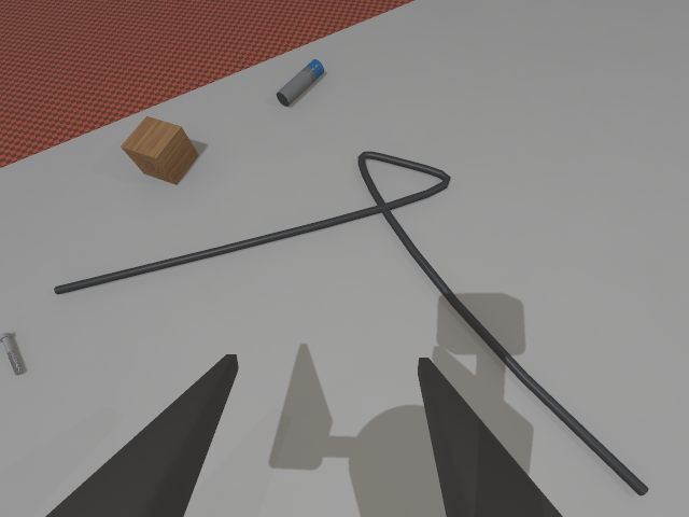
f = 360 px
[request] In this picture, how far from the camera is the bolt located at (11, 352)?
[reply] It's 230 mm away.
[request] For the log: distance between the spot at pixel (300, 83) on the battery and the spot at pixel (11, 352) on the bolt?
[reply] approx 287 mm
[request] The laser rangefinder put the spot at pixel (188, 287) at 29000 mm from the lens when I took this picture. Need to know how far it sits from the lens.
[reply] Roughly 248 mm. The 29000 mm figure must have the wrong number or unit.
